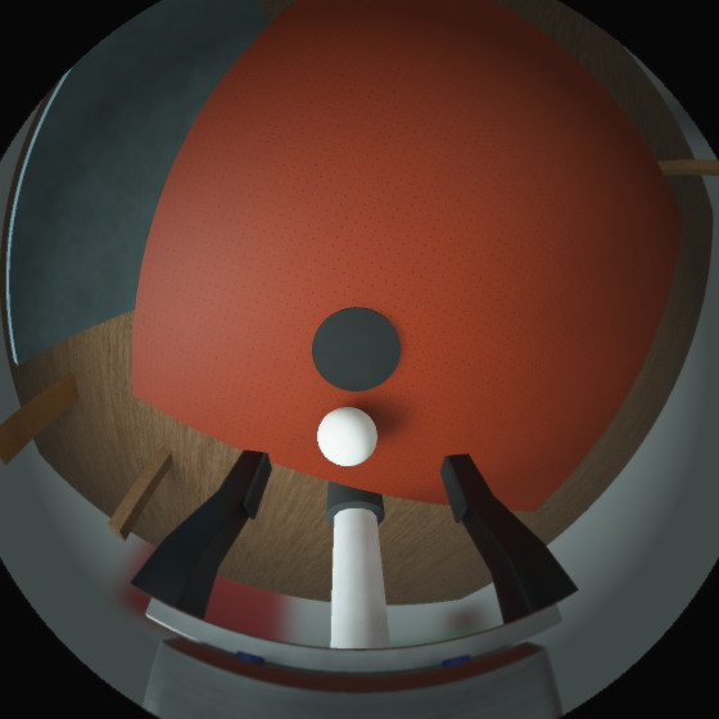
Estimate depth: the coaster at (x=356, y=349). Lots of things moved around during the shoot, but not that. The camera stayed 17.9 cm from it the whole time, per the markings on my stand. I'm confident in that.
17.9 cm

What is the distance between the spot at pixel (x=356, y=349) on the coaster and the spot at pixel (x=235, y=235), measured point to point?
approximately 11.8 cm

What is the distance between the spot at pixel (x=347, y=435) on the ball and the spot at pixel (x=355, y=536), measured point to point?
approximately 12.1 cm

